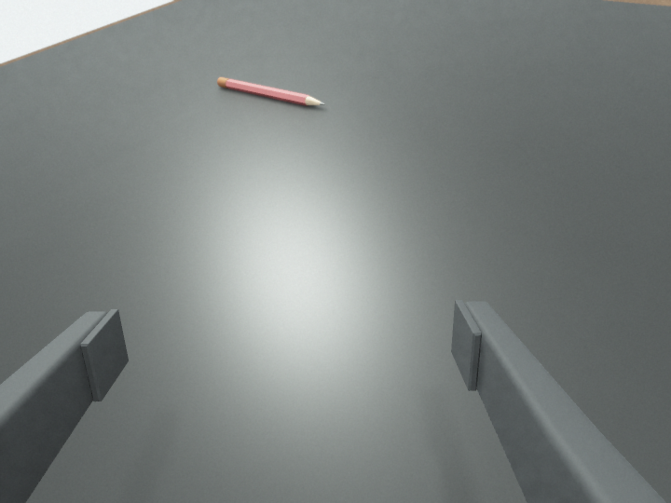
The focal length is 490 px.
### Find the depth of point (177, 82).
approx. 53 cm

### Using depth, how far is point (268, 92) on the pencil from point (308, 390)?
approx. 32 cm

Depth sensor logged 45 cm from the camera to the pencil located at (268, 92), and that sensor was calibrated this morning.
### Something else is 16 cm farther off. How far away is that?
61 cm

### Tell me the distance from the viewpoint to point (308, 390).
approx. 21.4 cm

